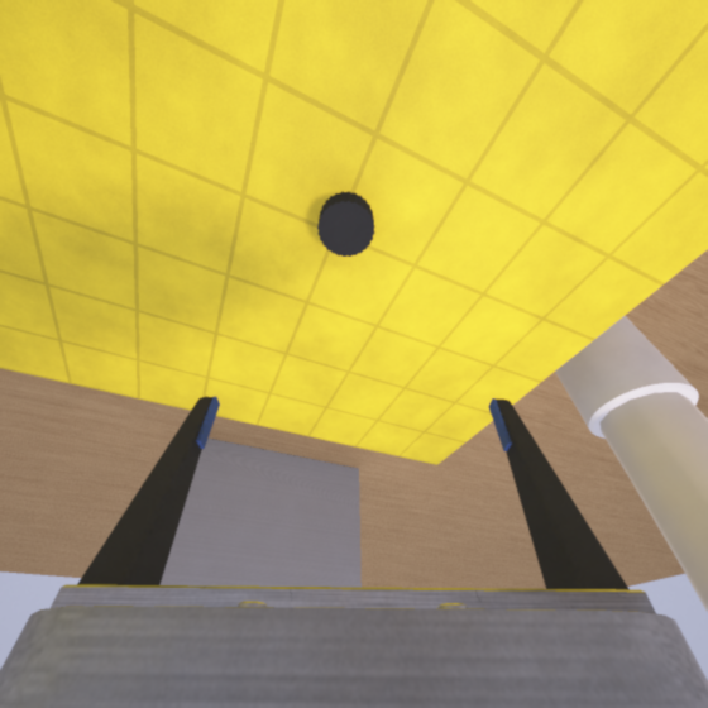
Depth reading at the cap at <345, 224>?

19.1 cm

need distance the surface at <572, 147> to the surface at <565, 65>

3.8 cm

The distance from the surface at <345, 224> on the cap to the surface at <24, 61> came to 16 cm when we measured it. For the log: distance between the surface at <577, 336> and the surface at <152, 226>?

31.6 cm

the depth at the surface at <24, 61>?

15 cm

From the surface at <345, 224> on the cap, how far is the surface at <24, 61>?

16 cm

